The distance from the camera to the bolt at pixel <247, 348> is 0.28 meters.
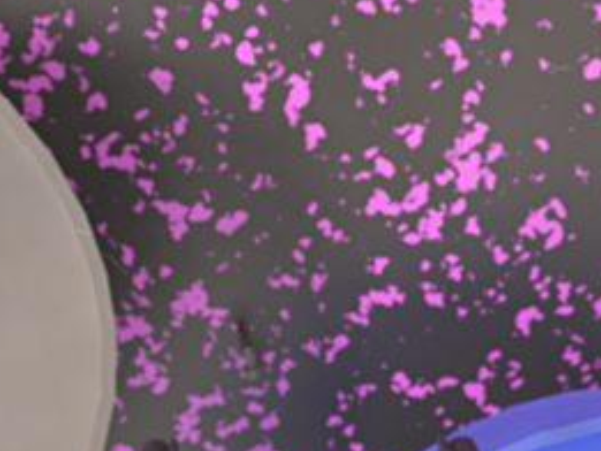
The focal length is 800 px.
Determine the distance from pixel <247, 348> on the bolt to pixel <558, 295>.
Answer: As the crow flies, pixel <247, 348> on the bolt to pixel <558, 295> is 0.11 meters.
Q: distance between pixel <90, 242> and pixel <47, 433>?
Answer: In the real scene, pixel <90, 242> and pixel <47, 433> are separated by 0.078 meters, point to point.
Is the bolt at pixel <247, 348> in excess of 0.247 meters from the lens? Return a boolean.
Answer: True
